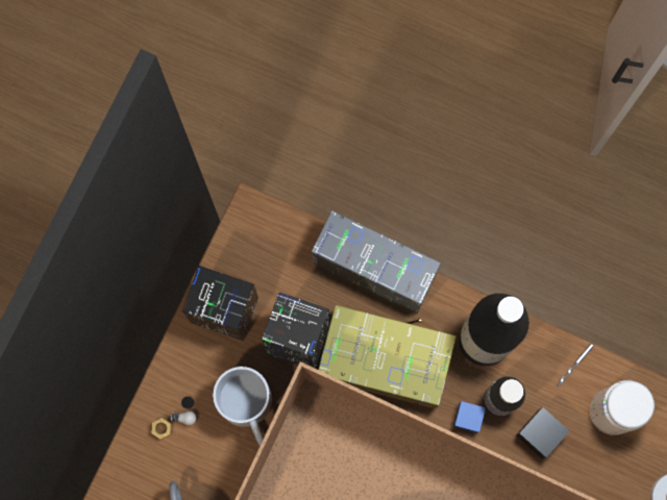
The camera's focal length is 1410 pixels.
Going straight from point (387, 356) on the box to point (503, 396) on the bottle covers 0.6 ft.
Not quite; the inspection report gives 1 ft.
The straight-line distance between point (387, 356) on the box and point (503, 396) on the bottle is 1 ft.
